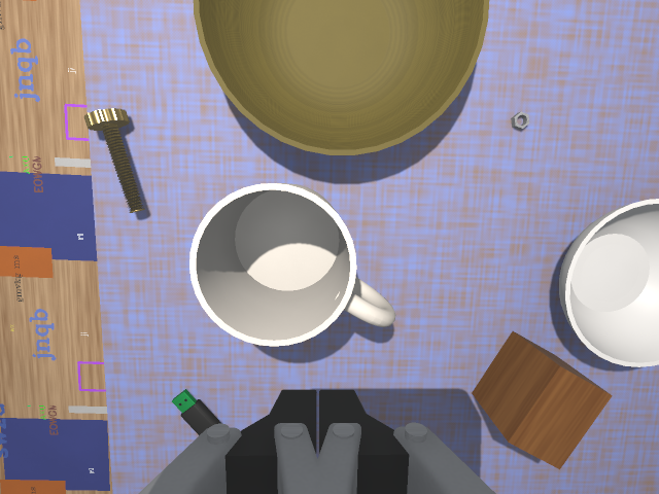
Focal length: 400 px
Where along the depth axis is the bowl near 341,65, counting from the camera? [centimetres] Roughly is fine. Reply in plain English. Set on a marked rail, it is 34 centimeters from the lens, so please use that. That's 34 centimeters.
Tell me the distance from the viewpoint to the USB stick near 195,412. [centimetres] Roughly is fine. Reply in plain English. 38 centimeters from the camera.
